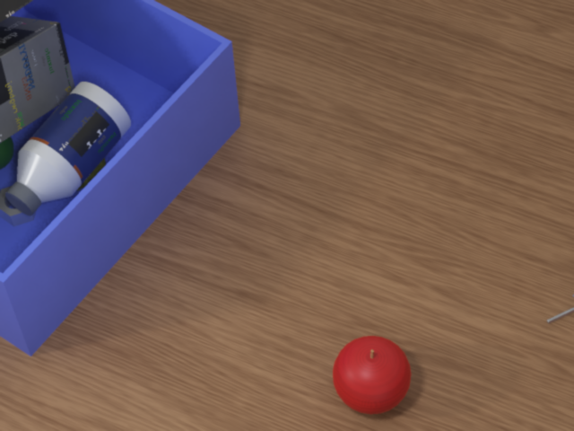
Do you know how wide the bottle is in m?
That'd be about 0.06 m.

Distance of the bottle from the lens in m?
Around 1.28 m.

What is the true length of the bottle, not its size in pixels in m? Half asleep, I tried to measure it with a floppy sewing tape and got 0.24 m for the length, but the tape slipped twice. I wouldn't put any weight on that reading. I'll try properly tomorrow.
It comes to about 0.13 m.

